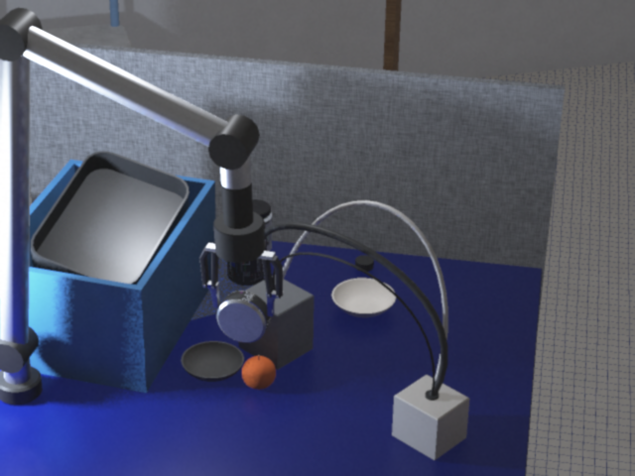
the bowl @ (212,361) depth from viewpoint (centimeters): 282
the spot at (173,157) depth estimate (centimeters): 351
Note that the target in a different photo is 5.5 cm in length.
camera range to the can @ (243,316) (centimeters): 250
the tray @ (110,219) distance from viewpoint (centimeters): 286
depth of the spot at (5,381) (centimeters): 270
